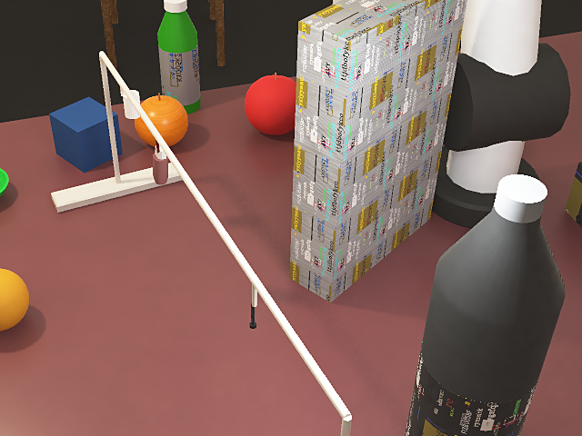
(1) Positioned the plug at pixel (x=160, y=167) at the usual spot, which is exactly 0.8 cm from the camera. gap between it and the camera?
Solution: It looks closer to 0.795 m, so I'd double-check that 0.8 cm.
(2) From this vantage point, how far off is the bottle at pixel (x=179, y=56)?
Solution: 1.101 m.
